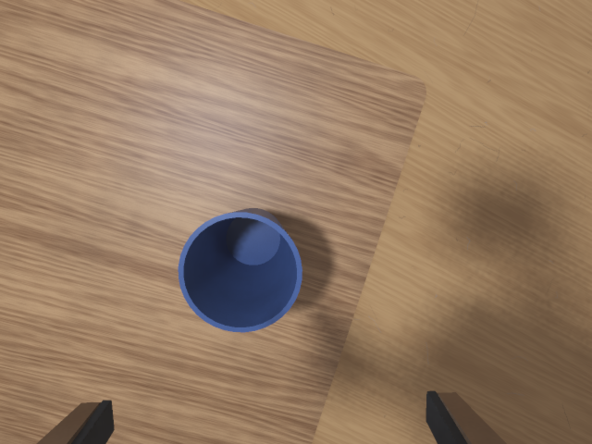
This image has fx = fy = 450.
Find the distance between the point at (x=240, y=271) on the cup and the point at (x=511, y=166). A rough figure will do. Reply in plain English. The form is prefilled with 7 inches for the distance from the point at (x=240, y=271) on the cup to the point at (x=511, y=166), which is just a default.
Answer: As the crow flies, the point at (x=240, y=271) on the cup to the point at (x=511, y=166) is 9 inches.
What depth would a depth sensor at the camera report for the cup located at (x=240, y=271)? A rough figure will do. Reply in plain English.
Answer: The cup located at (x=240, y=271) is at a depth of 14 inches.
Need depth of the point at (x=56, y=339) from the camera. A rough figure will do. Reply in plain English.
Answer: Relative to the camera, the point at (x=56, y=339) sits at a depth of 15 inches.
